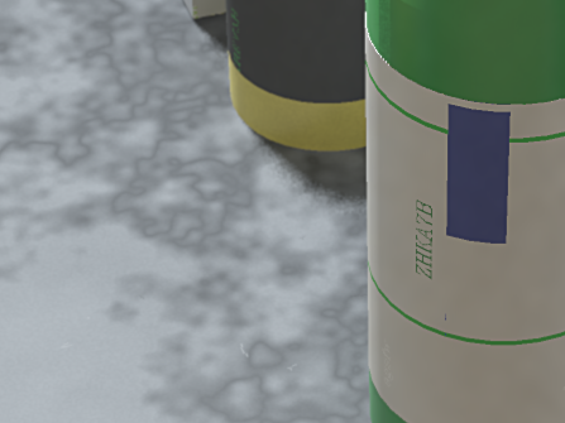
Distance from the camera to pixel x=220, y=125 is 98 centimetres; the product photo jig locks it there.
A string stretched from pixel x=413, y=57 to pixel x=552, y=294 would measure 9 centimetres.
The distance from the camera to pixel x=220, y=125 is 98 centimetres.
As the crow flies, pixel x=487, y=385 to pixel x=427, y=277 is 4 centimetres.
